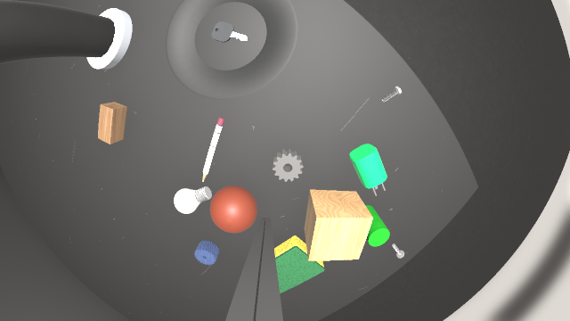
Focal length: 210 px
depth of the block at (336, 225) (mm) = 201
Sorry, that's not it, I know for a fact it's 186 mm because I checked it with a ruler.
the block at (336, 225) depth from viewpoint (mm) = 186
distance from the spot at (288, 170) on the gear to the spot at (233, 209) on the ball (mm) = 69
